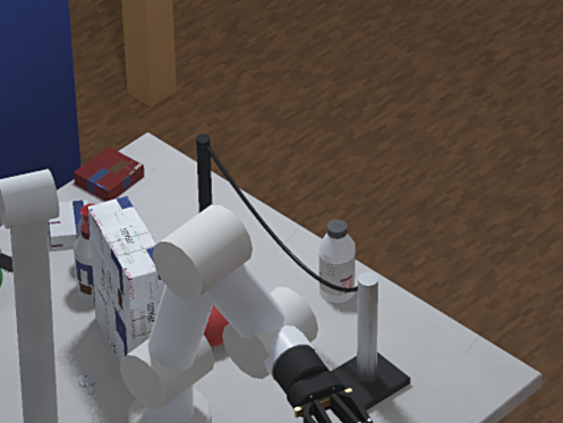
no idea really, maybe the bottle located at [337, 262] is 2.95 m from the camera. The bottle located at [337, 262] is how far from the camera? 4 m
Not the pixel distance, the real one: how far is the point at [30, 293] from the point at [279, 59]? 2.19 m
